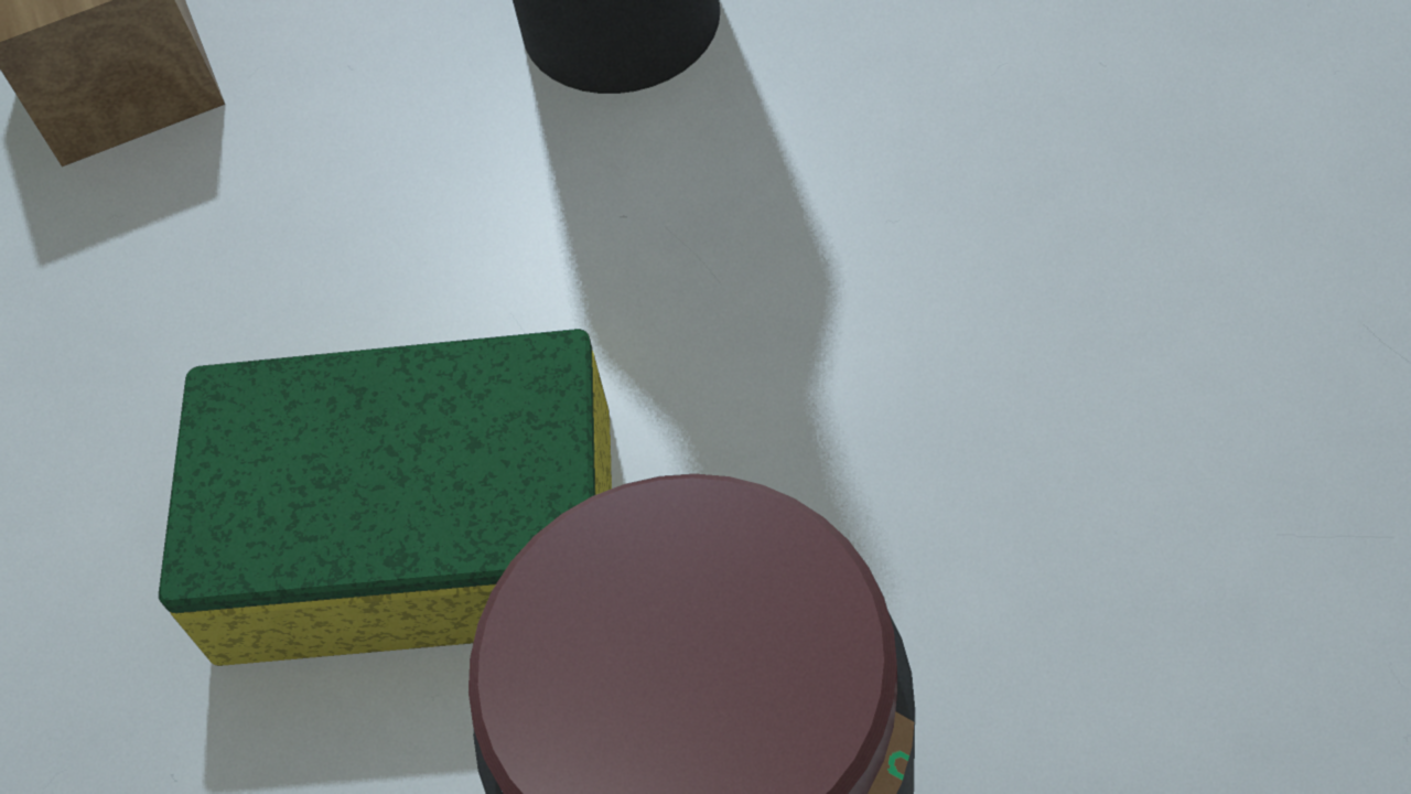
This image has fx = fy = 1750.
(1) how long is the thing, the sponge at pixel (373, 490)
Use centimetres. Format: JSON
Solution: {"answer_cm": 10.2}
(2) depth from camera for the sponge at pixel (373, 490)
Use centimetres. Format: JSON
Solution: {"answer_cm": 40.1}
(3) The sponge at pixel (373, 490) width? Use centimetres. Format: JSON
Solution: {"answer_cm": 7.2}
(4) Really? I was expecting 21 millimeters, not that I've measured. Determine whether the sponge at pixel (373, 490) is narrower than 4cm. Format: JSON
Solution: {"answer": false}
